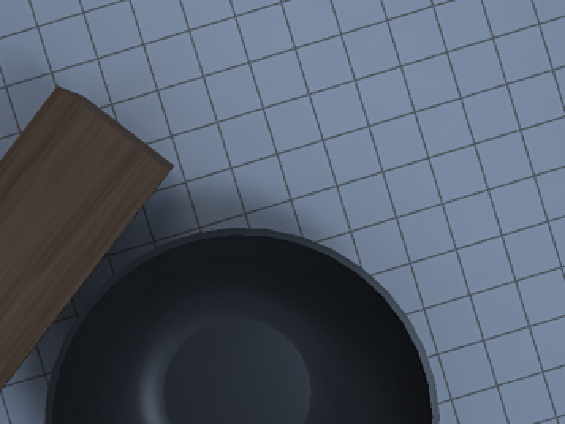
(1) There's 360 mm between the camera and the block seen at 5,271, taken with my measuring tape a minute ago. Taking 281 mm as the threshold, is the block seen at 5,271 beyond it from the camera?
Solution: yes
